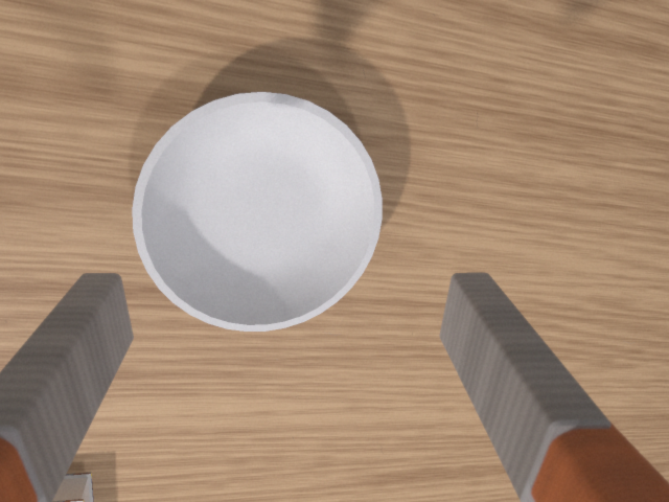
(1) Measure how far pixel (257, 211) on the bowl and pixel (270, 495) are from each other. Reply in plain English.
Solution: I get 0.163 m.
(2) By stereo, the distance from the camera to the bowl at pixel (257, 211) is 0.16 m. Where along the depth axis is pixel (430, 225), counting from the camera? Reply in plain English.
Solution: 0.187 m.
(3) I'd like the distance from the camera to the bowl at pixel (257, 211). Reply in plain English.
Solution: 0.16 m, as you mentioned.
